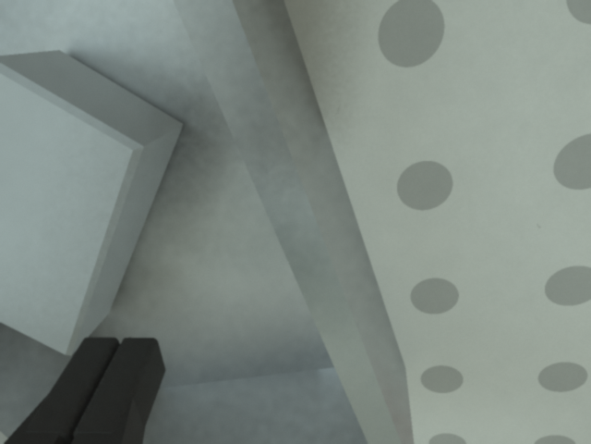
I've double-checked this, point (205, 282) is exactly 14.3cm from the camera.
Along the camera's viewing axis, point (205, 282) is 14.3cm out.
